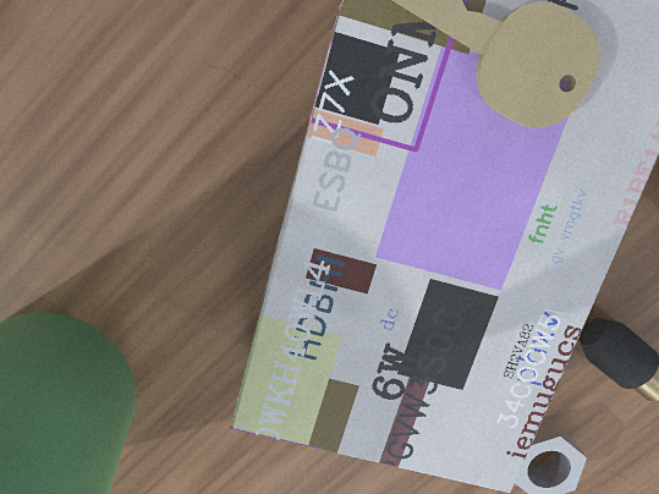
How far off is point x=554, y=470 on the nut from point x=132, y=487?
170 millimeters
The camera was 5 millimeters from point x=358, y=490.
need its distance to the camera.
I think there's been a mix-up: it looks like 241 millimeters, not 5 millimeters.
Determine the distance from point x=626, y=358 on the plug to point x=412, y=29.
140 millimeters
